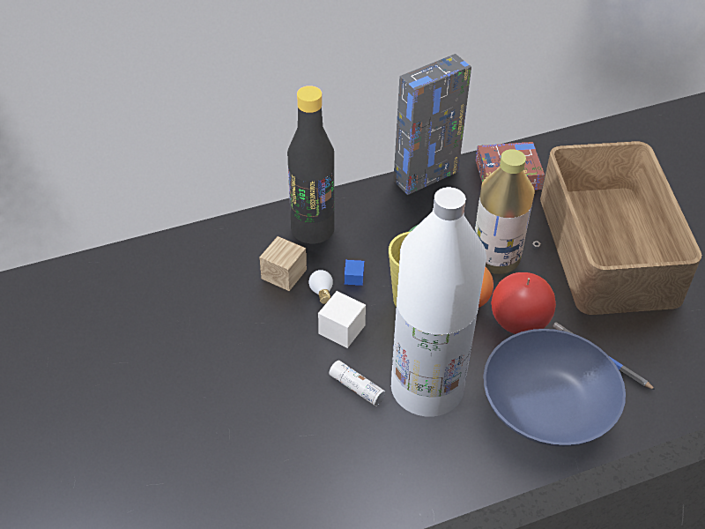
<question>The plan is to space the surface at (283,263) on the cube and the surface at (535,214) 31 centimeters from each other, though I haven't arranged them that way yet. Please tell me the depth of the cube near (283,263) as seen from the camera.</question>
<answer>125 centimeters</answer>
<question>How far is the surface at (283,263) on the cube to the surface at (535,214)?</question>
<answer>37 centimeters</answer>
